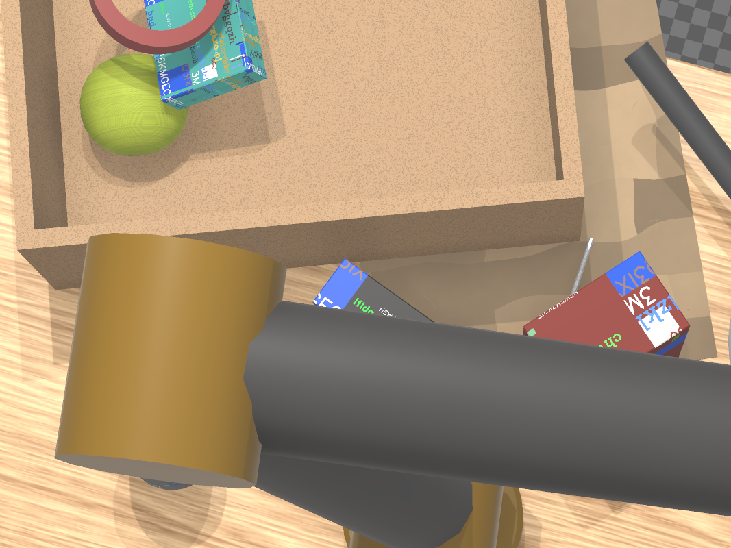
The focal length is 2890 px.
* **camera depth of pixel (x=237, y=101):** 2.22 metres.
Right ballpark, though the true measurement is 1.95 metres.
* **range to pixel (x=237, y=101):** 1.95 metres.
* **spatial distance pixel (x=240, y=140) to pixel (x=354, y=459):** 0.7 metres.
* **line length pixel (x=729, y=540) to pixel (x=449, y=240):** 0.27 metres.
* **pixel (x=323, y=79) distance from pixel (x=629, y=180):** 0.22 metres.
